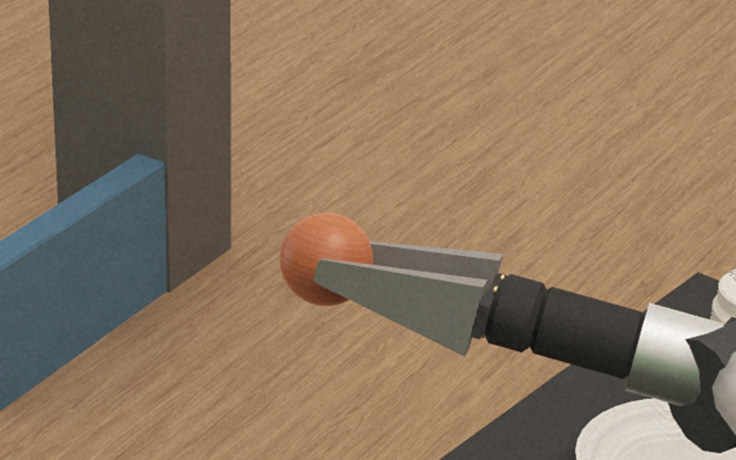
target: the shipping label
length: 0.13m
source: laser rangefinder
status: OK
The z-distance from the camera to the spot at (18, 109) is 4.1m.
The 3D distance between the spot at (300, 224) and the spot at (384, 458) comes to 1.83m.
